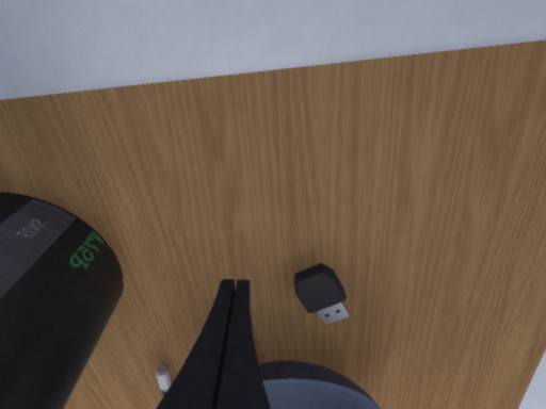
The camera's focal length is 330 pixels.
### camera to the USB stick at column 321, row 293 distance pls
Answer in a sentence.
The z-distance from the camera to the USB stick at column 321, row 293 is 14.2 cm.

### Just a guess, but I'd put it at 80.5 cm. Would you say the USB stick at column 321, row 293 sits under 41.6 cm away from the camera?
Yes

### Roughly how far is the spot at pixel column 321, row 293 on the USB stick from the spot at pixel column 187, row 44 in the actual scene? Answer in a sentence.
A string stretched from the spot at pixel column 321, row 293 on the USB stick to the spot at pixel column 187, row 44 would measure 10.7 cm.

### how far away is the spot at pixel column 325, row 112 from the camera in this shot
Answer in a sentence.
The camera is separated from the spot at pixel column 325, row 112 by 11.2 cm.

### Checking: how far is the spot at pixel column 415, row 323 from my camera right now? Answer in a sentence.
The depth at the spot at pixel column 415, row 323 is 16.5 cm.

